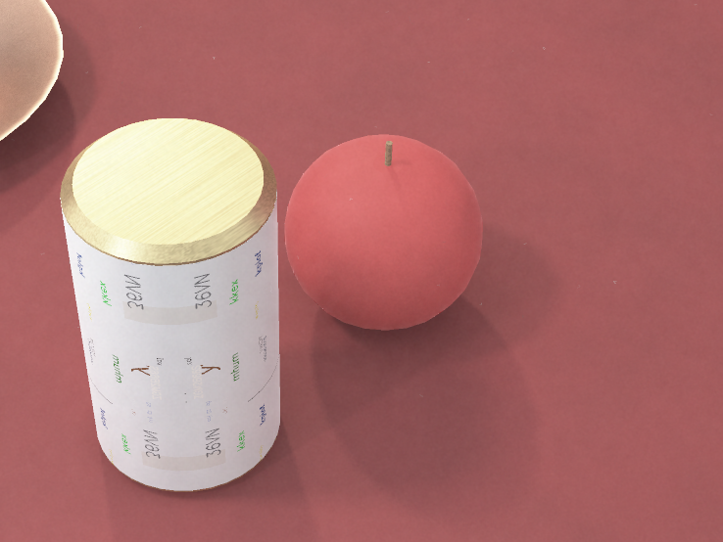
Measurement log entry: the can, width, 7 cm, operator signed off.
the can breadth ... 7 cm
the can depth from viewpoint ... 50 cm
